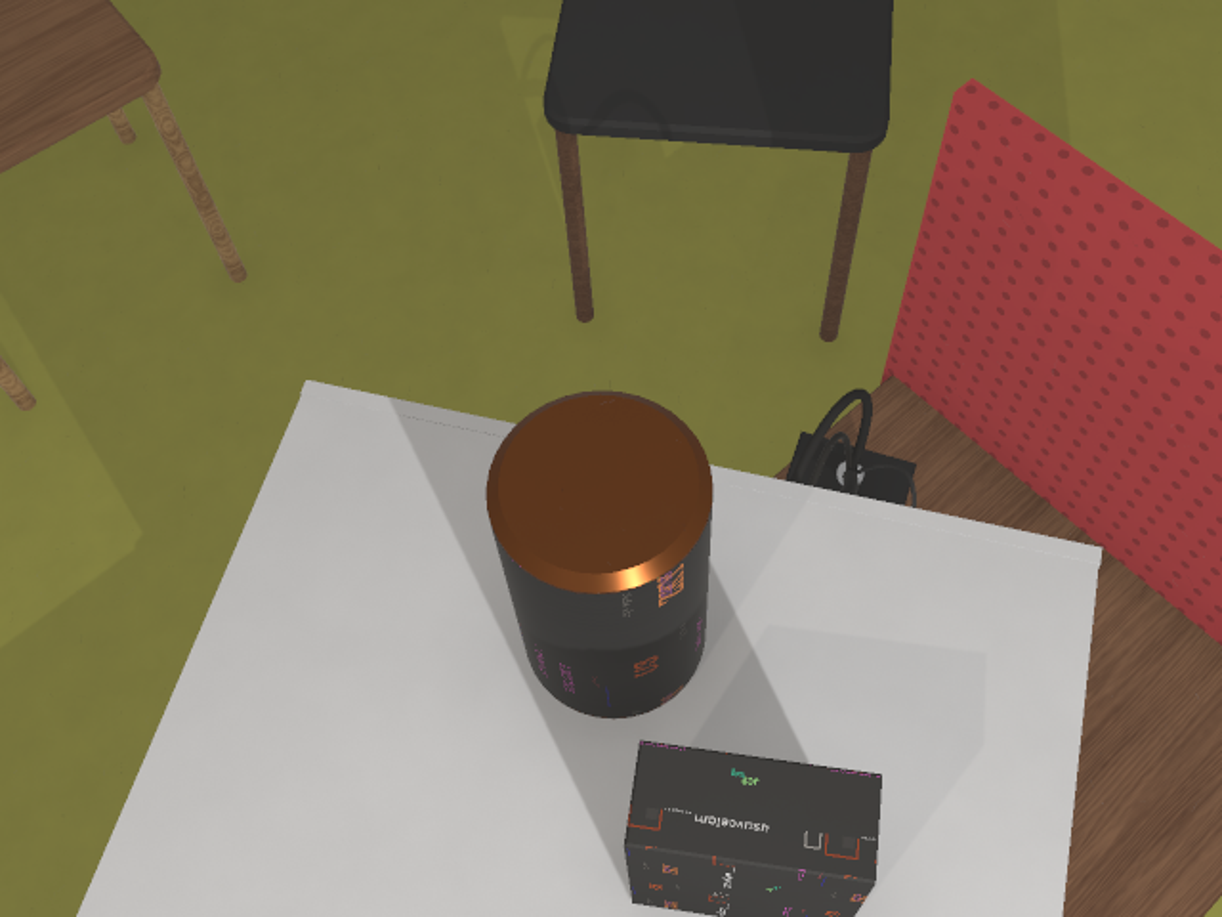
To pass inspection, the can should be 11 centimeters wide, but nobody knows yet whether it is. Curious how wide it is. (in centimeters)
About 6.2 centimeters.
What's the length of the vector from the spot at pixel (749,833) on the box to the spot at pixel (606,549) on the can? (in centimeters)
About 8.8 centimeters.
